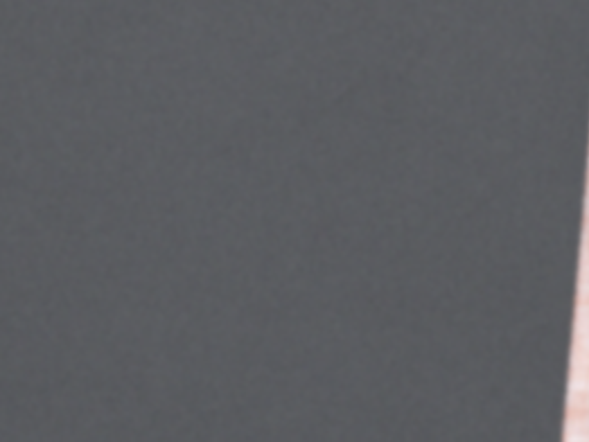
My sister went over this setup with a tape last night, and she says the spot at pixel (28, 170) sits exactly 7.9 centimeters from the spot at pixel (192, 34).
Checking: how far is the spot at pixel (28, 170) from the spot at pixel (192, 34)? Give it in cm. 7.9
